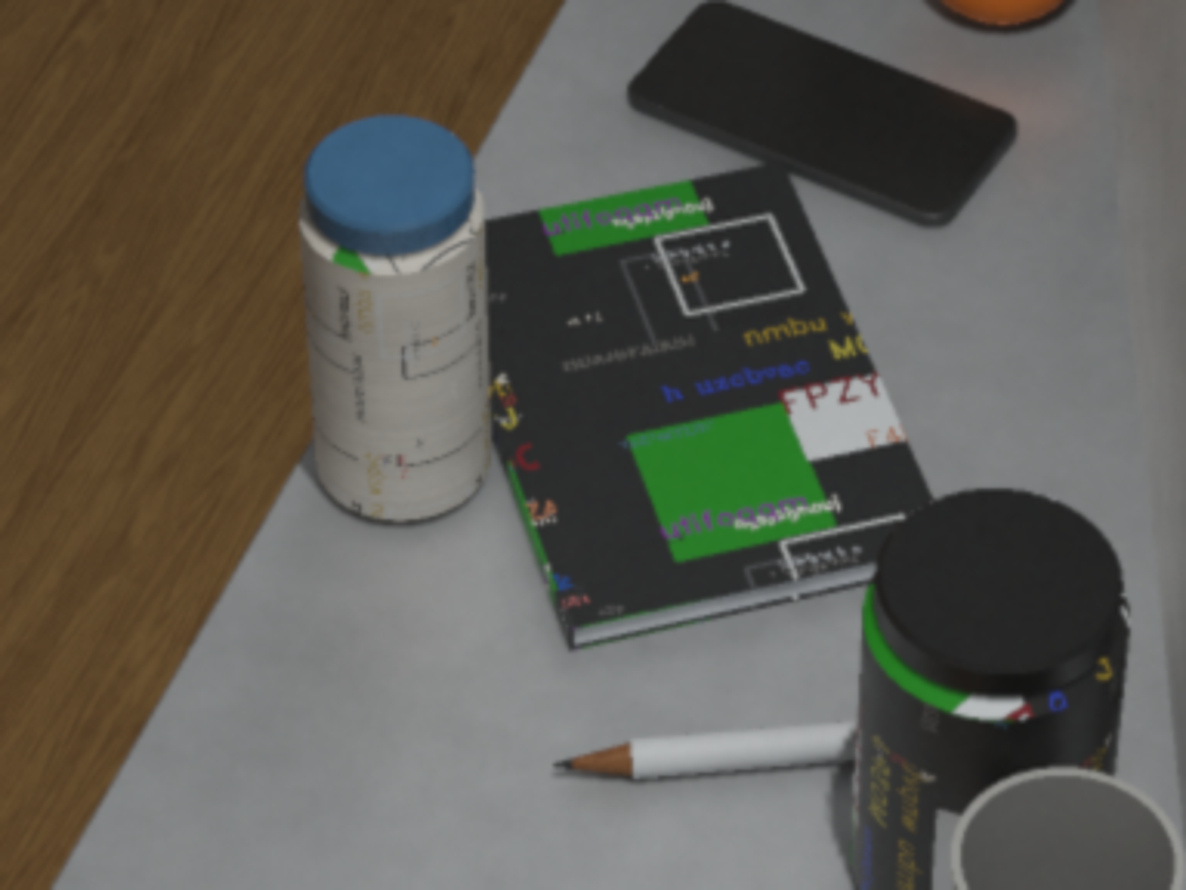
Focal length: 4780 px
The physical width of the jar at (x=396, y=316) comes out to 0.2 feet.
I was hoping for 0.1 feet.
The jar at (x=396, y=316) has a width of 0.2 feet.
